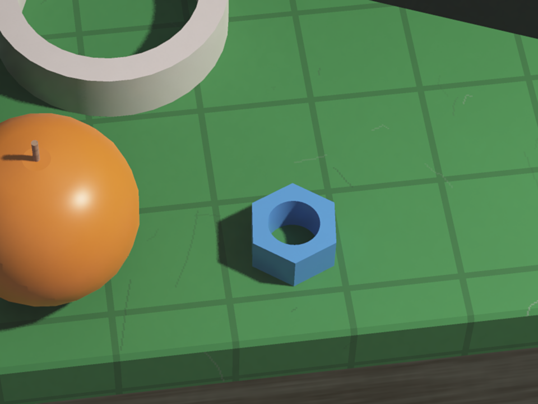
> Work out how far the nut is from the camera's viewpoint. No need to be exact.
Roughly 0.83 m.
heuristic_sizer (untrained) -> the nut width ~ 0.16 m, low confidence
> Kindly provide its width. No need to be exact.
Roughly 0.03 m.
